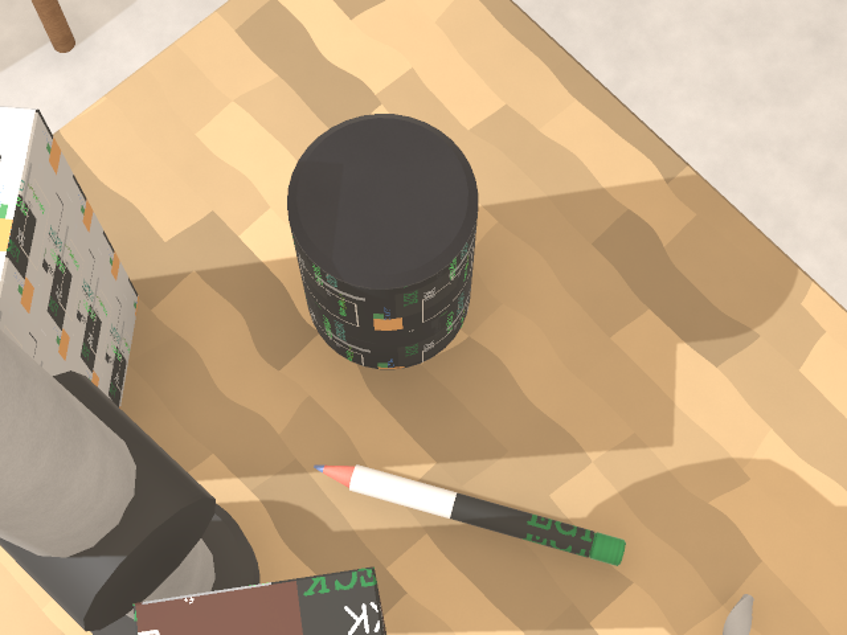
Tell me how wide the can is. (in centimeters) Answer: About 7 cm.
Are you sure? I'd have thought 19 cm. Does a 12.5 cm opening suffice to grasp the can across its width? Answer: Yes.
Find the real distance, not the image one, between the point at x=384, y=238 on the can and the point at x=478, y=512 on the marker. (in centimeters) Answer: About 13.5 cm.
